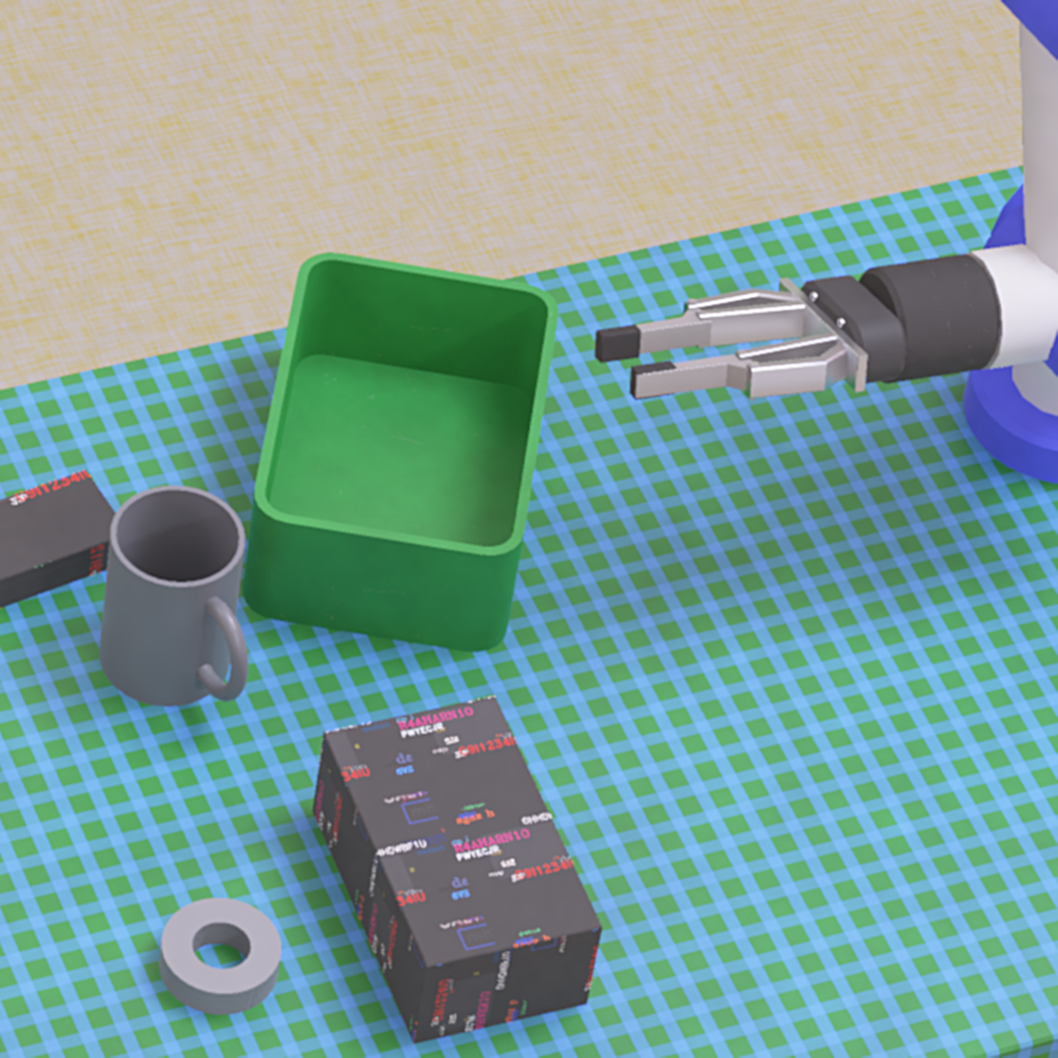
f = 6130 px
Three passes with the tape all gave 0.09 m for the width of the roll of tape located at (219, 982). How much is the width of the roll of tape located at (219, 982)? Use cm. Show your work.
Actual size ≈ 9.0 cm, as given
No estimate is needed, so the answer is 9.0 cm.
